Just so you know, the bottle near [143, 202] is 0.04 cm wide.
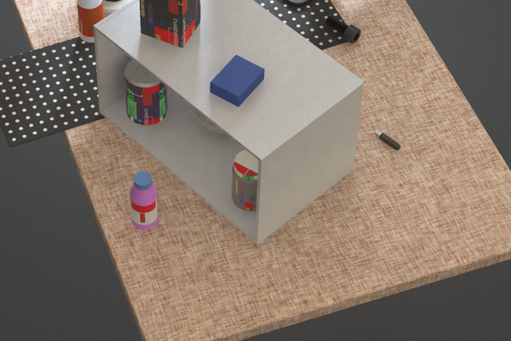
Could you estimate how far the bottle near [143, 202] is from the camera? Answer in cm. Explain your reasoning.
0.04 cm can't be right, so I'll go by the picture.
True span ~ 4.4 cm
Edges: (130, 201), (157, 200)
Span in pixels = sqrt((157 - 130)**2 + (201 - 200)**2) = 27 px
Focal length ~ 1580 px
Distance from the camera = focal length * true span / span in pixels = 1580 * 4.4 / 27 = 257.5 cm
